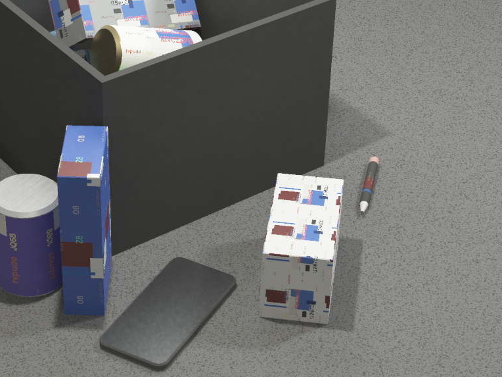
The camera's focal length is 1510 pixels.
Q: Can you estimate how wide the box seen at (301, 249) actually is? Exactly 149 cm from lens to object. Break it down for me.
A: Depth = 149.0 cm (as stated)
Opposite edges: (264, 244), (336, 252)
Apparent size = sqrt((336 - 264)^2 + (252 - 244)^2) = 72 px
Real size = depth * apparent size / focal length = 149.0 * 72 / 1510 = 7.1 cm
